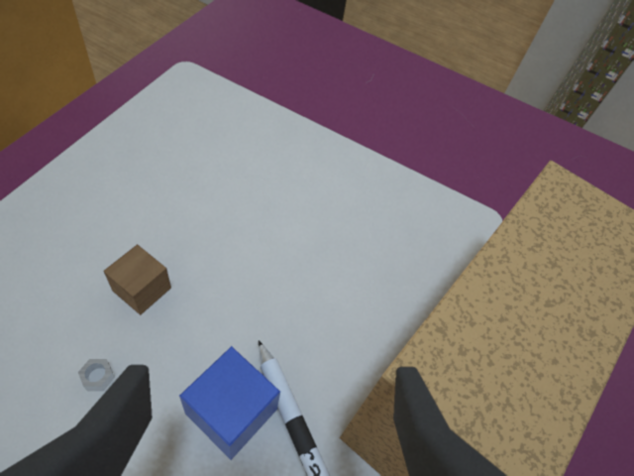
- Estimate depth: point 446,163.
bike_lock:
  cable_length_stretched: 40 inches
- Approx. 13.4 inches.
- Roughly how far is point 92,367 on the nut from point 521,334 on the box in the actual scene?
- Approx. 7.3 inches.
